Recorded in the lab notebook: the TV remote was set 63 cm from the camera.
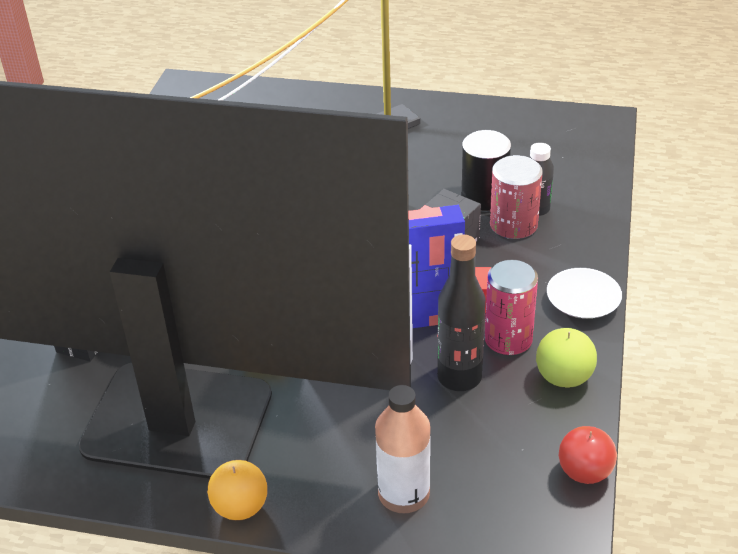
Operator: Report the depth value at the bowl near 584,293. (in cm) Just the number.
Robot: 161.5
